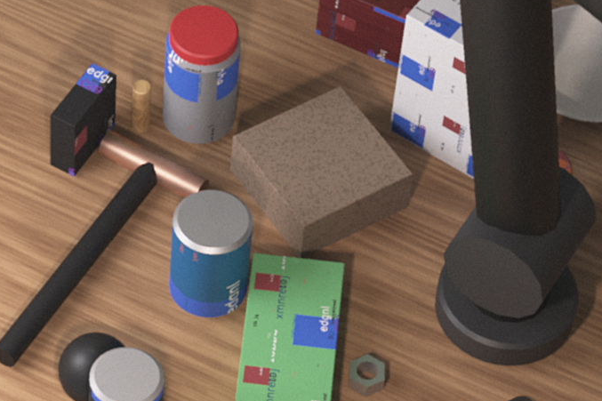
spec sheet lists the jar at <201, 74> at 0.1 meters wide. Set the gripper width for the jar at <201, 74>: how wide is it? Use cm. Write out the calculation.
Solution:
Physical size ≈ 10.0 cm (your figure)
So the width is 10.0 cm.
